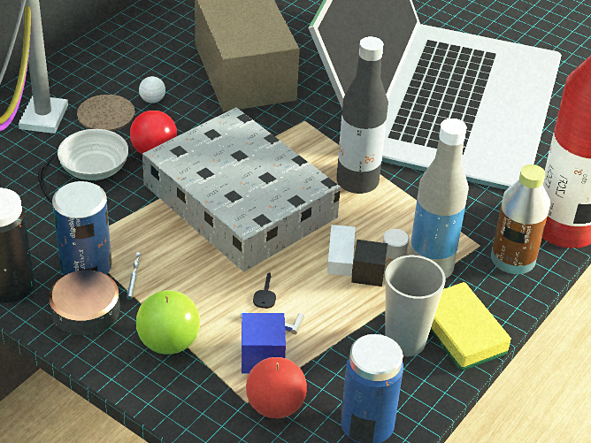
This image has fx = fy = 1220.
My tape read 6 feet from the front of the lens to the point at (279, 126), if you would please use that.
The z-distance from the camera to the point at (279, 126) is 6 feet.
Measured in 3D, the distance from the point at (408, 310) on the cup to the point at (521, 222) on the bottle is 0.7 feet.
